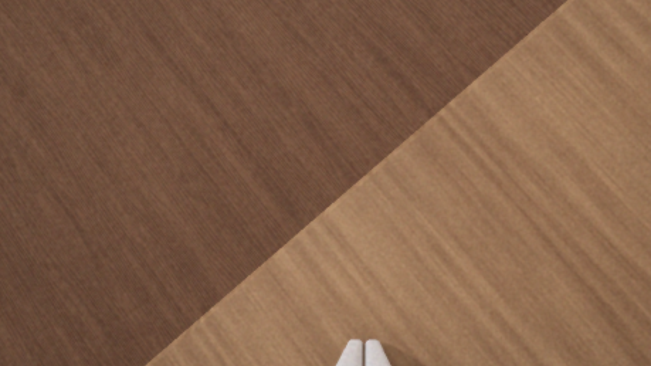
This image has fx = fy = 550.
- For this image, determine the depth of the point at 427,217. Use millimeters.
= 172
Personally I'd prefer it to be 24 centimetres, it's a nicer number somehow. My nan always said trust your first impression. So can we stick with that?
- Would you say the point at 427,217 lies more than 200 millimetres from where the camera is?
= Nope
